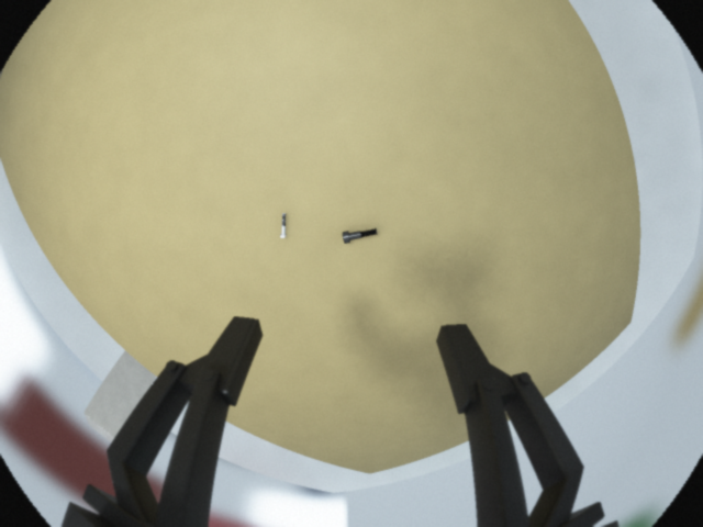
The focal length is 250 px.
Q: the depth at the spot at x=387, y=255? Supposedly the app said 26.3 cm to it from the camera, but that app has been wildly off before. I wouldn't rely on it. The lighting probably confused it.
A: 26.4 cm
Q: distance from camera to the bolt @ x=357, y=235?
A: 24.2 cm
